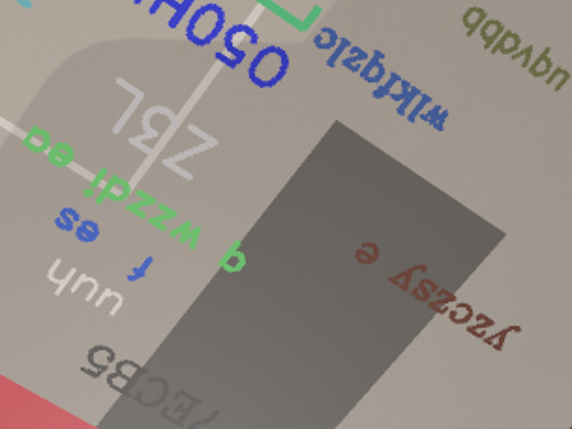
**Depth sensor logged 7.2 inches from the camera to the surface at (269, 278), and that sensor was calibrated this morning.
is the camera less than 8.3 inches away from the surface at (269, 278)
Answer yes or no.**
yes

